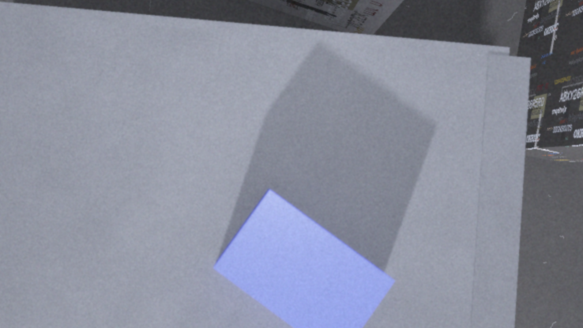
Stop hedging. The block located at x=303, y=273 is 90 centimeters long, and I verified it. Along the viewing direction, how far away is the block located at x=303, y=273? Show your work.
90 centimeters can't be right, so I'll go by the picture.
Real span ≈ 5.5 cm
Edges: (240, 228), (366, 319)
Span in pixels = sqrt((366 - 240)^2 + (319 - 228)^2) = 155 px
Focal length ≈ 730 px
Distance = focal length * real span / span in pixels = 730 * 5.5 / 155 = 25.9 cm
